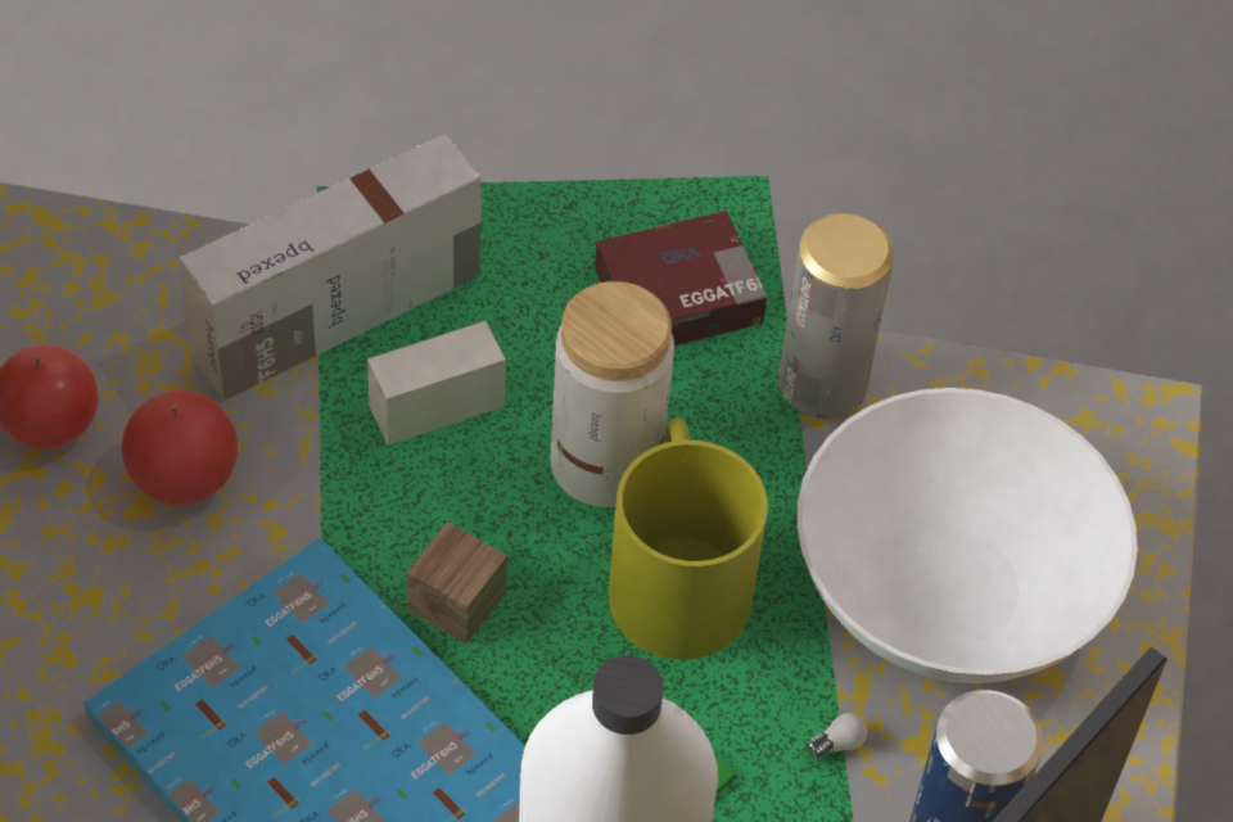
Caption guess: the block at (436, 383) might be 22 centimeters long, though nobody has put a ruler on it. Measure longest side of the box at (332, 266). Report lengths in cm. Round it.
I make the box at (332, 266) about 19 centimeters.
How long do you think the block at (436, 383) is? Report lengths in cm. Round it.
Around 8 centimeters, longest side.
